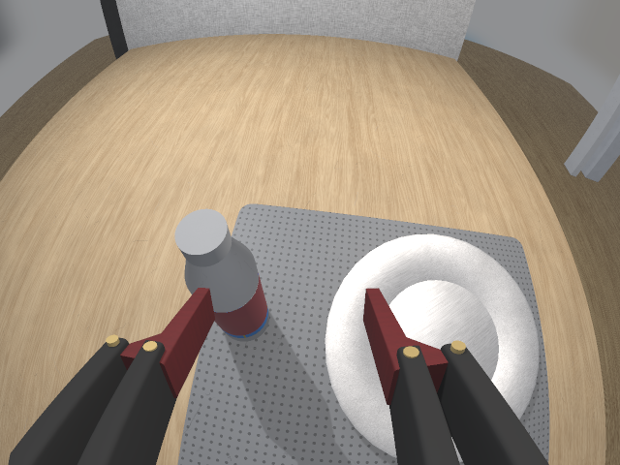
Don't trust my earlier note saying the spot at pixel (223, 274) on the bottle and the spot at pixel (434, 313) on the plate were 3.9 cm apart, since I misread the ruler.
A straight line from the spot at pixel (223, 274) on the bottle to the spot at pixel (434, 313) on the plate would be 22.2 cm long.
